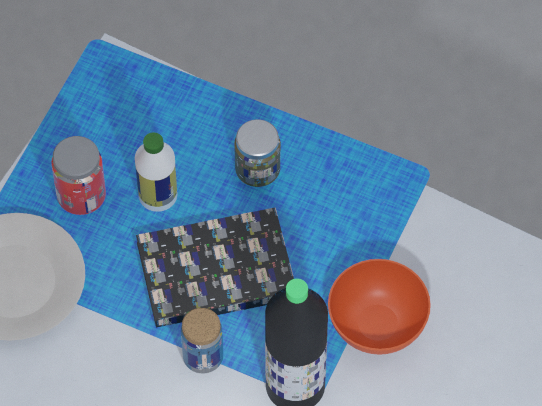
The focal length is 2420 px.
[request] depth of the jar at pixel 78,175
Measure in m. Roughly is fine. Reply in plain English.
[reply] Estimated at 3.6 m.
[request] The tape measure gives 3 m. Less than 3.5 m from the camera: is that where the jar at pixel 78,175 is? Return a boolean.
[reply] True
